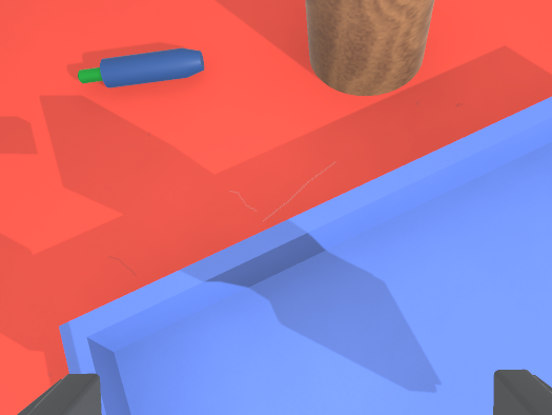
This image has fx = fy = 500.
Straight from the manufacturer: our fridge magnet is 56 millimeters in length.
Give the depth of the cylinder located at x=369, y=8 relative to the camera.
Somewhere near 154 millimeters.
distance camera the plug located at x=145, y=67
Looks like 196 millimeters.
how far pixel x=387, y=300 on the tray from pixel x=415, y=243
Somewhere around 21 millimeters.
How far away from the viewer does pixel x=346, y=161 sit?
Roughly 177 millimeters from the viewpoint.
